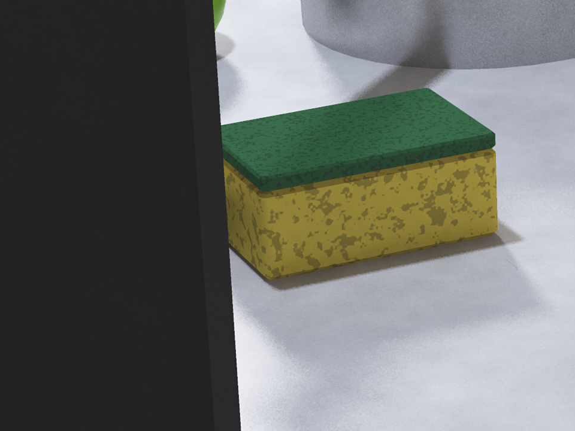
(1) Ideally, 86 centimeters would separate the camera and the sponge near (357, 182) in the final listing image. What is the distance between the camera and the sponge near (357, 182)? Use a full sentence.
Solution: The distance from the camera to the sponge near (357, 182) is 97 centimeters.
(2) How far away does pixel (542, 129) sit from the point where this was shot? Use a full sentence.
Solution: The depth of pixel (542, 129) is 111 centimeters.
